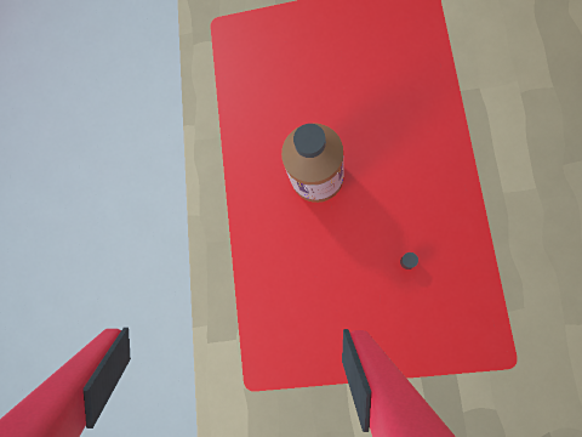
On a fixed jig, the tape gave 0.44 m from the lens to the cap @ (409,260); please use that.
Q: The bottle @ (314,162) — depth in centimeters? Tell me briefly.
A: Depth: 39 centimetres.
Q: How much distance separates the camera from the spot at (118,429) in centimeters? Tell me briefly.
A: 98 centimetres.
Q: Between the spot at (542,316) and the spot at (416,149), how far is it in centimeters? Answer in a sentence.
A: I get 18.8 centimetres.
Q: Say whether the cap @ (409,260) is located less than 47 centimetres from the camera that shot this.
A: yes
